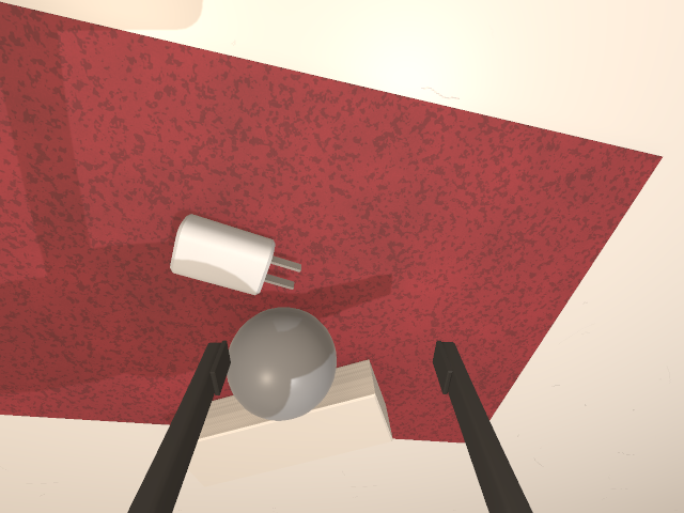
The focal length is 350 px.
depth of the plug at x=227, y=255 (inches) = 7
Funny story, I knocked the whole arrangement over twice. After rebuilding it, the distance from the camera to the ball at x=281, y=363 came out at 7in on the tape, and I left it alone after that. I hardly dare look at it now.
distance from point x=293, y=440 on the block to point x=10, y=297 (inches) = 8
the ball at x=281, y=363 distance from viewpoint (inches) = 7
